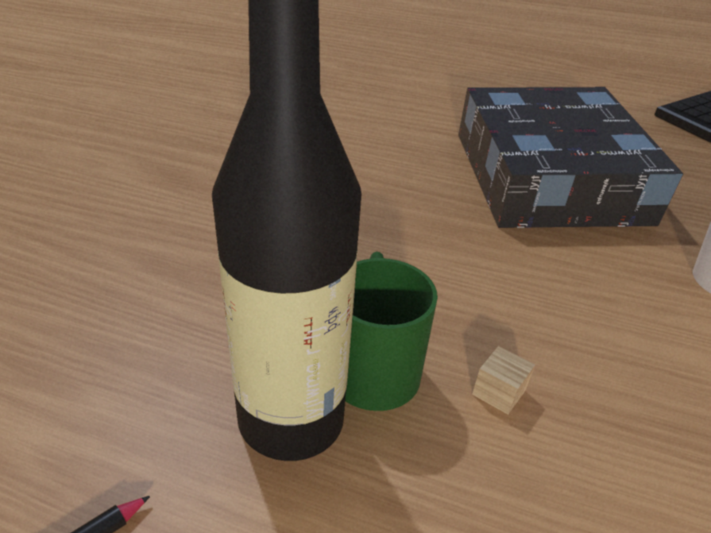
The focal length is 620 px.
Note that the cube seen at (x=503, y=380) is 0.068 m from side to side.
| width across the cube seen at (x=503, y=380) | 0.068 m |
